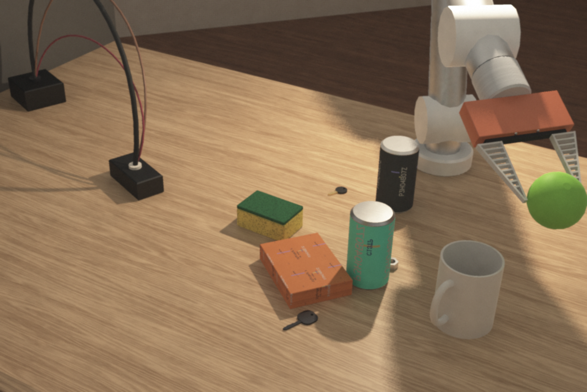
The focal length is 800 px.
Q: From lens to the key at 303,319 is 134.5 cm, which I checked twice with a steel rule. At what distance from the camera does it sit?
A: 134.5 cm.
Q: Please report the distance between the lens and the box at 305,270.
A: 141 cm.
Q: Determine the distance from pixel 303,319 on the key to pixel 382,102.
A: 259 cm.
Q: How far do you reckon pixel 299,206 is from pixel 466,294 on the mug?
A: 41.7 cm.
